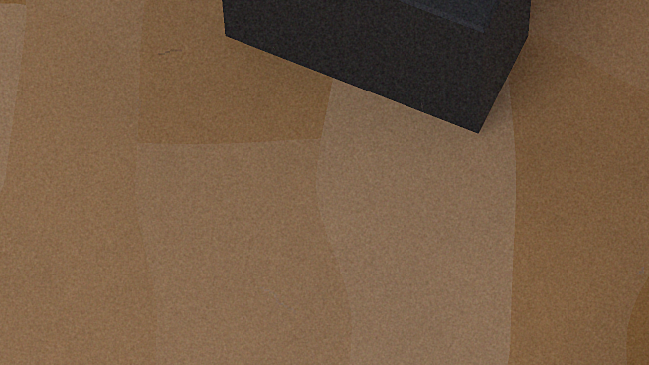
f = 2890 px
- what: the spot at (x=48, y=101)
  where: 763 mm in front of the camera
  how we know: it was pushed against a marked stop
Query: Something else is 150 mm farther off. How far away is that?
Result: 913 mm
